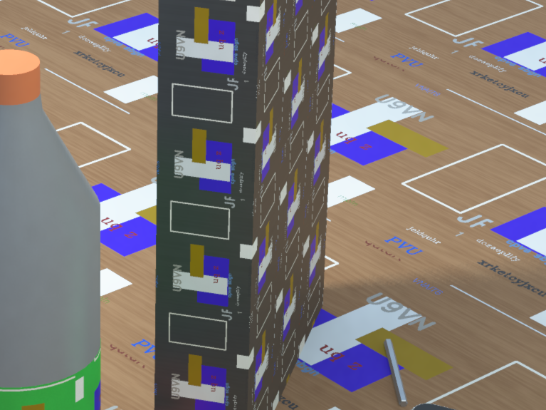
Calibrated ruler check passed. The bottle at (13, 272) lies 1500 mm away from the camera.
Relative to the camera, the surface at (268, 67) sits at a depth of 1698 mm.
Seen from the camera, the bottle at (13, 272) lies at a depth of 1500 mm.
